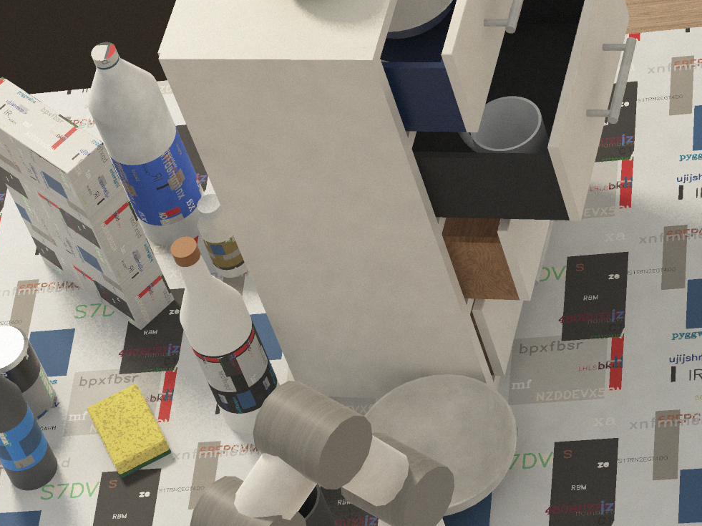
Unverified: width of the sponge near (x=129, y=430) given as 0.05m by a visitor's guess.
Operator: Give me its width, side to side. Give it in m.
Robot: Approximately 0.07m.
